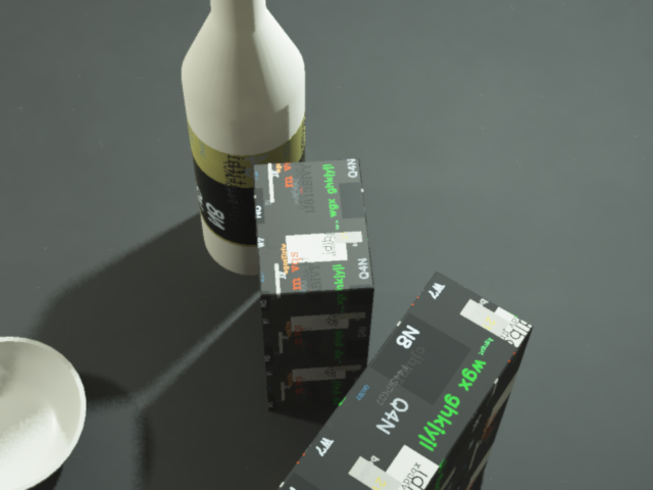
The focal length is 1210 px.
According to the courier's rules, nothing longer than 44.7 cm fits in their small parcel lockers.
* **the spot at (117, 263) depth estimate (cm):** 88.7
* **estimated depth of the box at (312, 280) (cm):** 69.3
